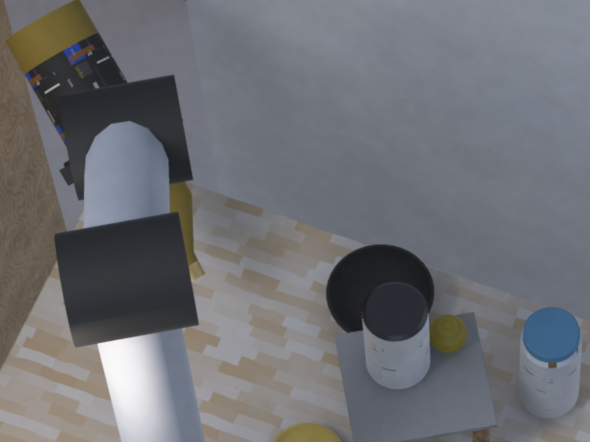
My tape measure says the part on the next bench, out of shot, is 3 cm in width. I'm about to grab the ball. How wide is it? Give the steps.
Depth ~ 292.0 cm
Edge pixels: (429, 333), (466, 333)
Span in pixels = 466 - 429 = 37 px
Focal length ~ 2860 px
Physical span = depth * span in pixels / focal length = 292.0 * 37 / 2860 = 3.8 cm
